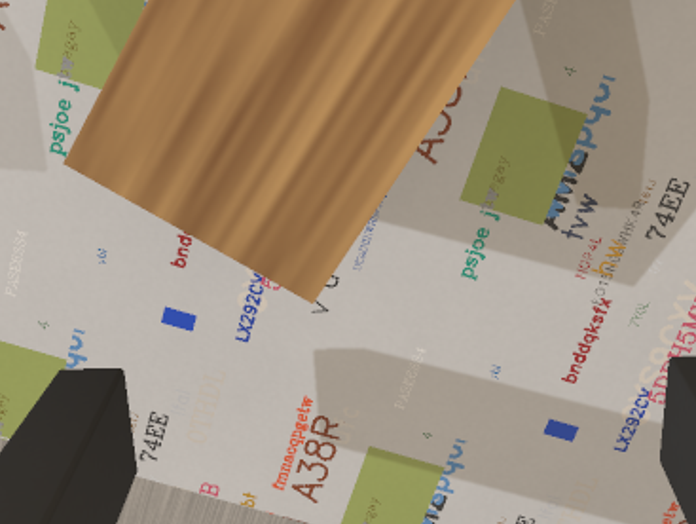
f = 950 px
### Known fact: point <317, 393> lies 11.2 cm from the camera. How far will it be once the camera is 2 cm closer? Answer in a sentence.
Going by the figure you gave, it's 9.2 cm.

